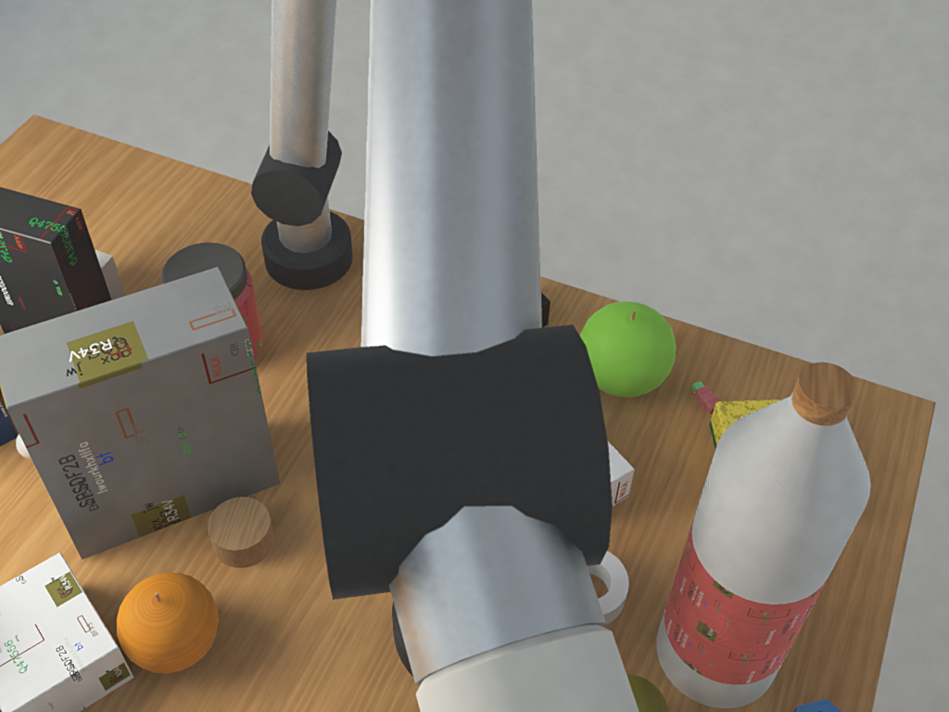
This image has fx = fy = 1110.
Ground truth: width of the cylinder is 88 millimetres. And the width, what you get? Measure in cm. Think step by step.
Physical span = 8.8 cm, as given
No estimate is needed, so the answer is 8.8 cm.
